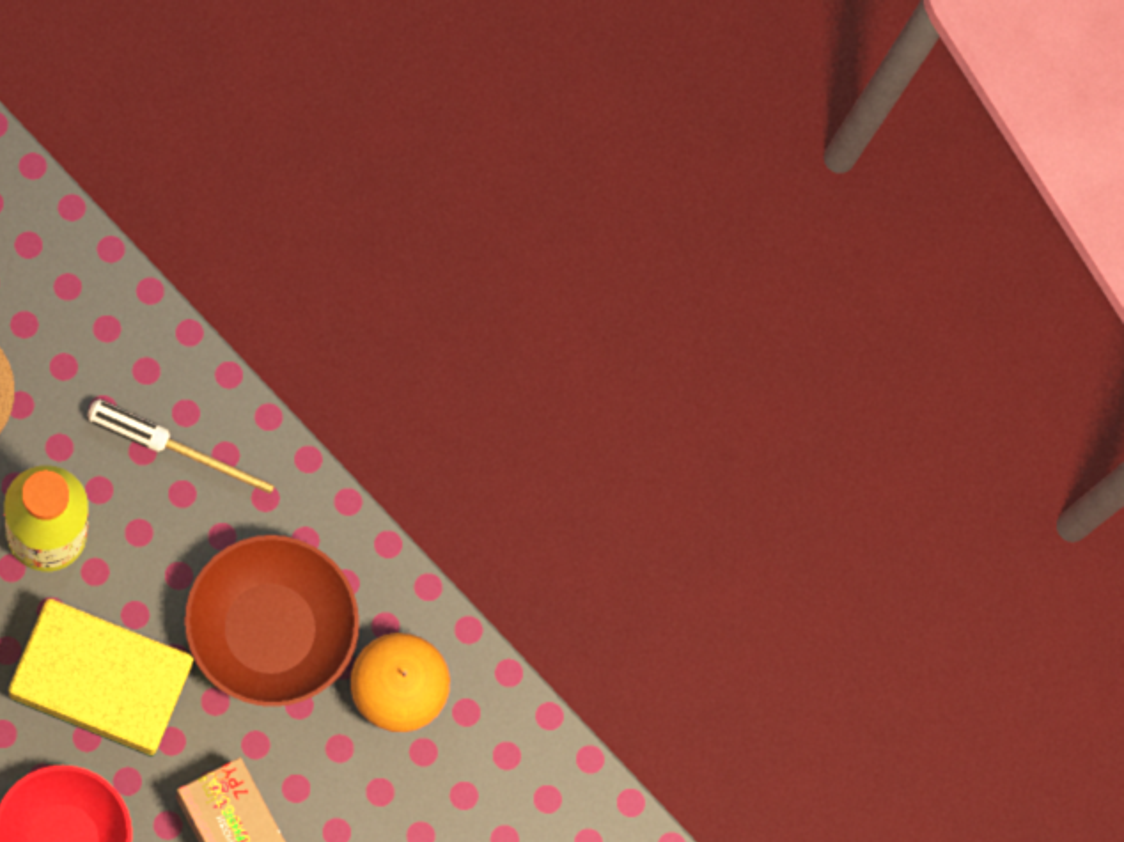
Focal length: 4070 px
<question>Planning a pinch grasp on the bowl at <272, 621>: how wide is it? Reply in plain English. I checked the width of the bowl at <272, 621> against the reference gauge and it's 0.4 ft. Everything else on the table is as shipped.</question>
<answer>Based on your figure, 0.4 ft.</answer>
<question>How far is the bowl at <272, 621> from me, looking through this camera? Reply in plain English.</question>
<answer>The camera is 9.6 ft from the bowl at <272, 621>.</answer>
